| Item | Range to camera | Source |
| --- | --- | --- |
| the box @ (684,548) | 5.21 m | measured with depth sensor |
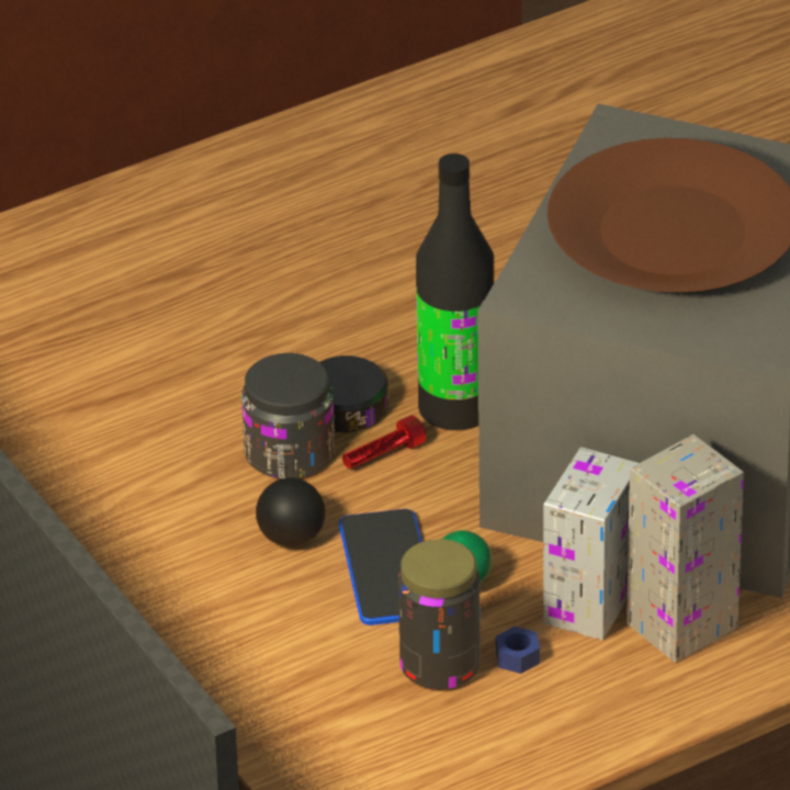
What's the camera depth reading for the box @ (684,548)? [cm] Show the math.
Distance from the camera = 521.0 cm (as stated)
So the depth is 521.0 cm.
